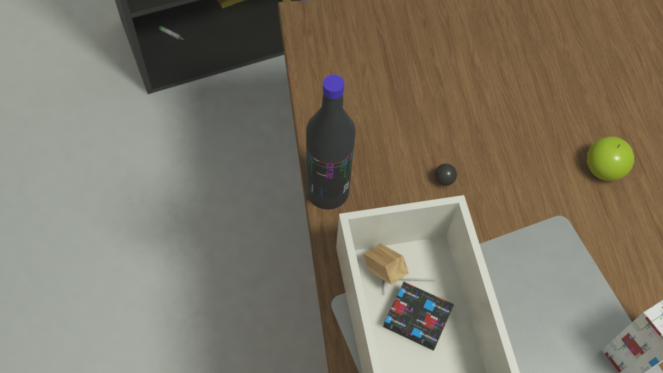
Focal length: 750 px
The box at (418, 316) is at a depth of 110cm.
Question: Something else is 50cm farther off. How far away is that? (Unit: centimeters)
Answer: It works out to 160cm.

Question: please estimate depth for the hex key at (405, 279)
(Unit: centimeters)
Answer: 115.4cm from the camera.

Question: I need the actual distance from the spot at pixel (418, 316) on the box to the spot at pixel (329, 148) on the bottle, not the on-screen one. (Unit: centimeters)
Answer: It comes to 28.1cm.

